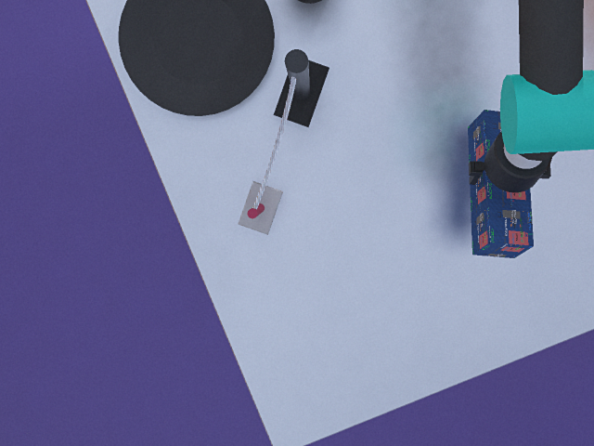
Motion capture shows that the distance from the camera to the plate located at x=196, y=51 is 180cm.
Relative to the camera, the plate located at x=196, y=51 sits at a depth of 180cm.
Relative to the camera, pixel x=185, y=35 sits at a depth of 179.9cm.
